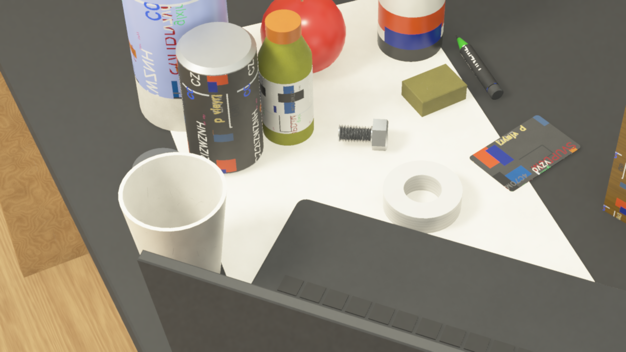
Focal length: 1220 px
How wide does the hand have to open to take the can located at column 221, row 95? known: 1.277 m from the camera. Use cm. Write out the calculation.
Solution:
Depth ≈ 127.7 cm (your figure)
Opposite edges: (182, 101), (259, 95)
Span in pixels = √((259 - 182)² + (101 - 95)²) = 77 px
Physical span = depth × span in pixels / focal length = 127.7 × 77 / 1220 = 8.1 cm
